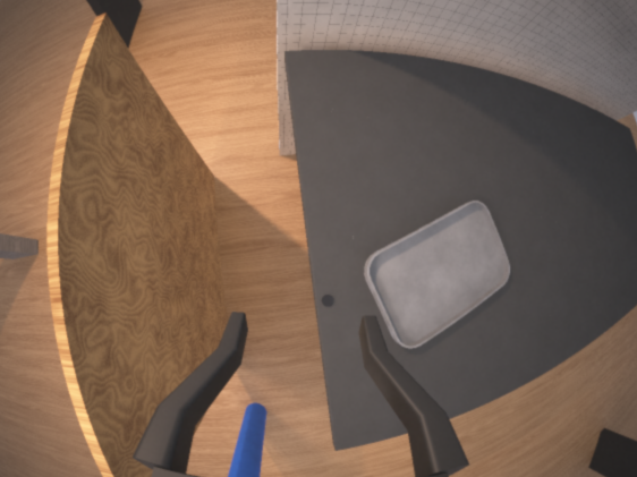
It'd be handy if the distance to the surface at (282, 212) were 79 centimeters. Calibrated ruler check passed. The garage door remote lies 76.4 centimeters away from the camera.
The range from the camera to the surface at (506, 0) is 34.3 centimeters.
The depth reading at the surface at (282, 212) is 110.7 centimeters.
